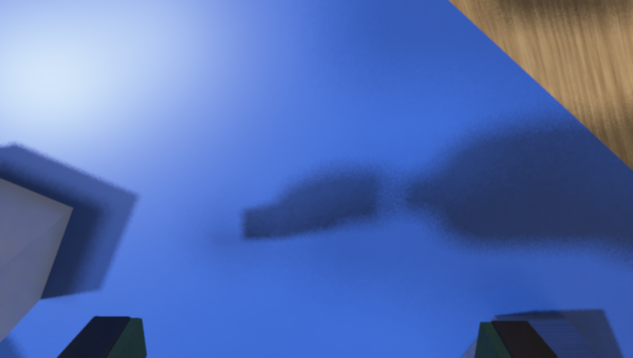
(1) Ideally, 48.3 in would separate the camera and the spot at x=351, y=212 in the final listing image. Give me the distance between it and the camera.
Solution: Approximately 5.2 in.
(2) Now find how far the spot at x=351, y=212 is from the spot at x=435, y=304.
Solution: Approximately 1.7 in.
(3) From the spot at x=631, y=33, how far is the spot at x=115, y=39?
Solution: Approximately 5.2 in.
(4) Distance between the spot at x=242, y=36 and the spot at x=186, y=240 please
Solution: Approximately 2.4 in.
